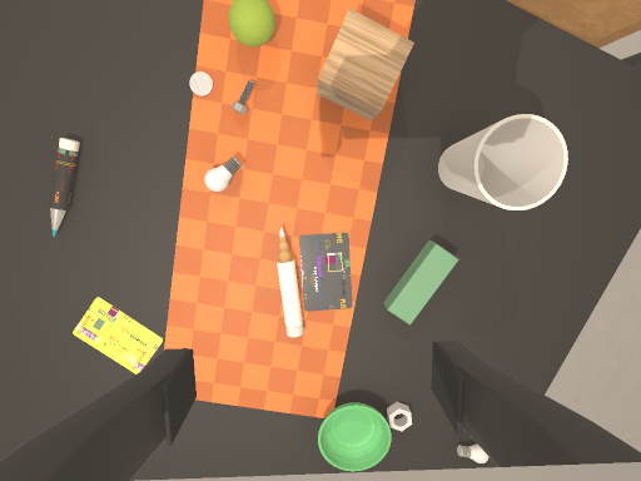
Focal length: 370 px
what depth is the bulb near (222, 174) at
37.1 cm
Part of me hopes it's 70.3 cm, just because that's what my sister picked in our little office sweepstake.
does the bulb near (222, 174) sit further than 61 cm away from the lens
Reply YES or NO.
NO
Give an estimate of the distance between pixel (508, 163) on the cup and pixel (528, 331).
20.3 cm
